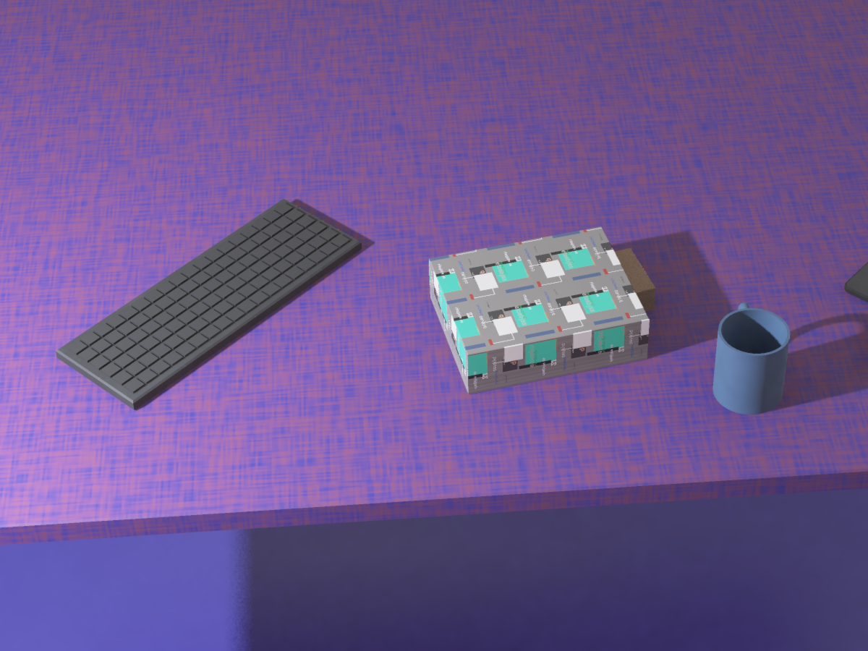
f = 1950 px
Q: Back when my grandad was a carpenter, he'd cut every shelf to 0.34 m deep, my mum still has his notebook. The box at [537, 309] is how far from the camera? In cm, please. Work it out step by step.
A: Physical size: about 21.4 cm
Endpoints: (443, 327), (634, 289)
Apparent size = sqrt((634 - 443)^2 + (327 - 289)^2) = 195 px
Depth = focal length * physical size / apparent size = 1950 * 21.4 / 195 = 214.0 cm
